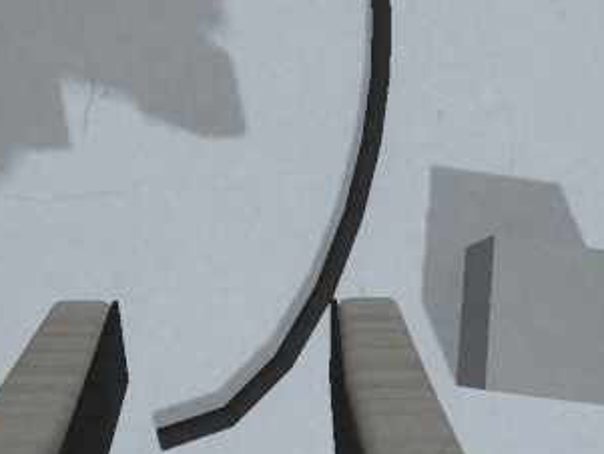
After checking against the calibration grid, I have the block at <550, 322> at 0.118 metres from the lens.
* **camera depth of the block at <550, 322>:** 0.118 metres
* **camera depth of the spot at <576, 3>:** 0.144 metres
